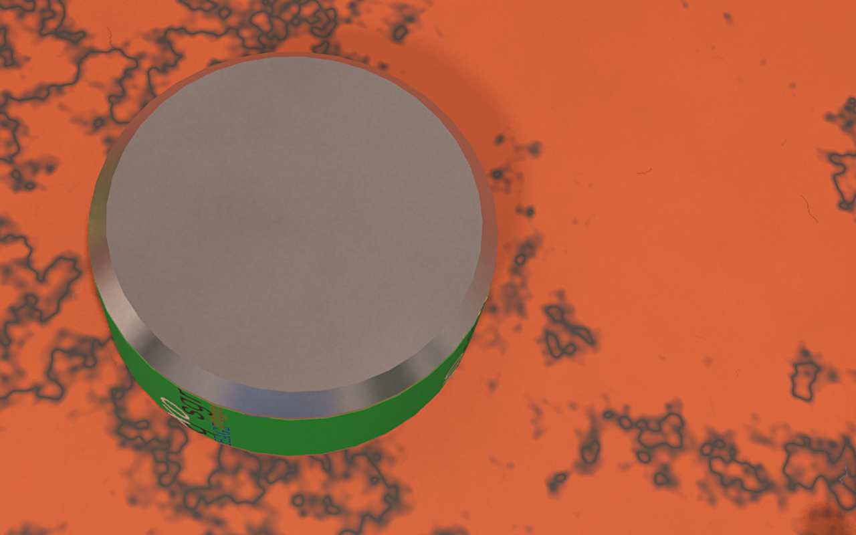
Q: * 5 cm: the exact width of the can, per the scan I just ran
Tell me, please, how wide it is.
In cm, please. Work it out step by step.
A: Actual size = 5.0 cm (given)
No estimate is needed, so the answer is 5.0 cm.
